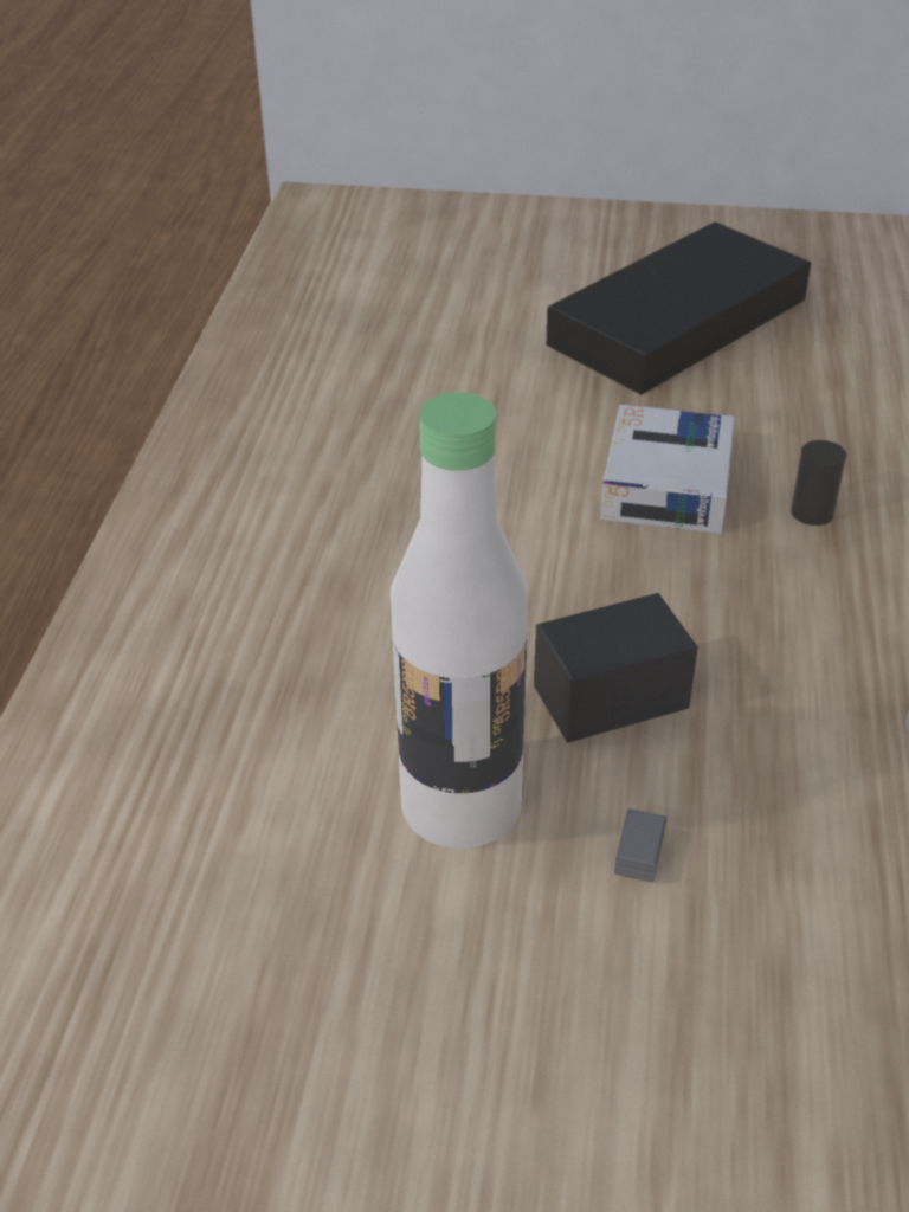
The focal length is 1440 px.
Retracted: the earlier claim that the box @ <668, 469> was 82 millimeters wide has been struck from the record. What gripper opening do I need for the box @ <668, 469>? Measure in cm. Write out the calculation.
Distance: about 87.9 cm
Edge pixels: (607, 461), (728, 475)
Apparent size = sqrt((728 - 607)^2 + (475 - 461)^2) = 122 px
Physical size = distance * apparent size / focal length = 87.9 * 122 / 1440 = 7.4 cm
